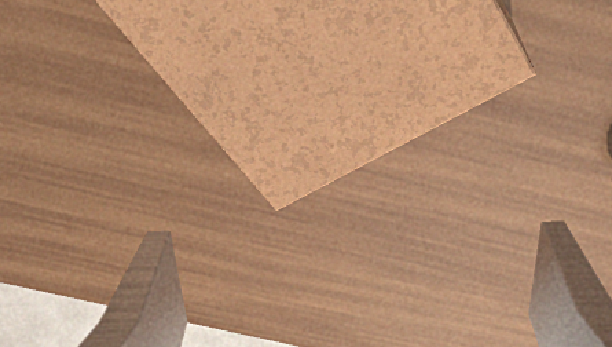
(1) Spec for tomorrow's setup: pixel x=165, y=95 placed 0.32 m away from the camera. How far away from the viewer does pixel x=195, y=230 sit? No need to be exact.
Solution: approximately 0.31 m
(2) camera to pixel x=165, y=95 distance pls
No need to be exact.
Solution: approximately 0.27 m
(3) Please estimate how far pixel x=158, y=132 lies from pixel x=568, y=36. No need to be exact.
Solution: approximately 0.16 m
